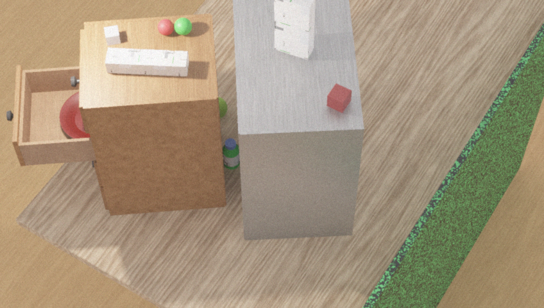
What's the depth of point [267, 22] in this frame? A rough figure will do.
271 centimetres
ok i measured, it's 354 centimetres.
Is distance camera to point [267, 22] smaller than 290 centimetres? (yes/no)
no
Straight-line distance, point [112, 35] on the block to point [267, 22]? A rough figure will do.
49 centimetres
